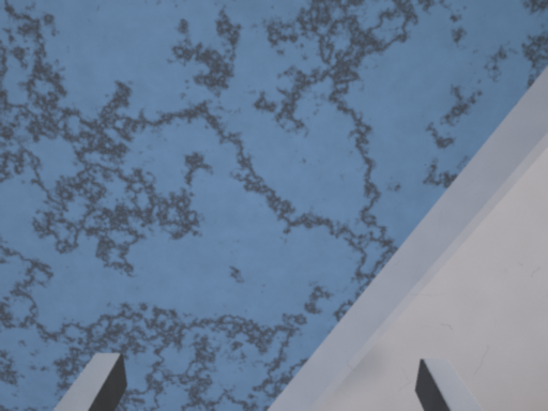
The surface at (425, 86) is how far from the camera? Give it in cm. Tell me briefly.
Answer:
Roughly 96.7 centimeters from the viewpoint.
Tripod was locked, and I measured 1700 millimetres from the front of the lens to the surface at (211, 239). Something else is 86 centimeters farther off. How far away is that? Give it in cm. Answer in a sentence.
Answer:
Going by the figure you gave, it's 256 centimeters.
